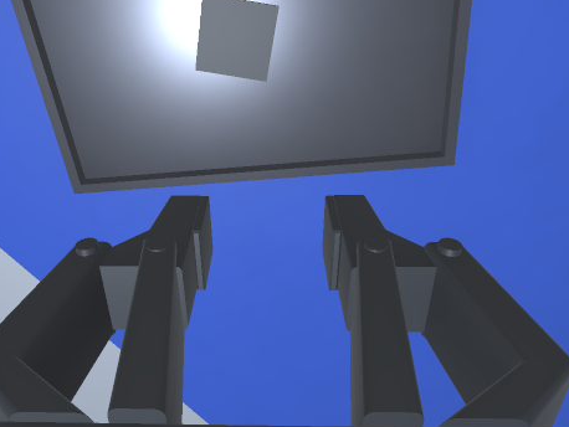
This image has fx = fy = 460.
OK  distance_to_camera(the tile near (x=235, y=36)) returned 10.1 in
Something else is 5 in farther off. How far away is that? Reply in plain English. That would be 15.1 in.
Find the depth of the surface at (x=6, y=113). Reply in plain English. 11.1 in.
